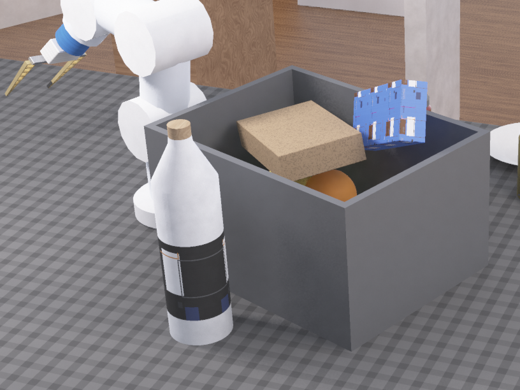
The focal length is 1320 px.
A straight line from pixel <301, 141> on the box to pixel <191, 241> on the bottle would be 0.24 m long.
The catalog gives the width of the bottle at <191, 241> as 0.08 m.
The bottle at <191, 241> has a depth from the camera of 1.59 m.
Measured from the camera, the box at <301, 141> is 1.72 m away.
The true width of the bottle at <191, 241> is 0.08 m.
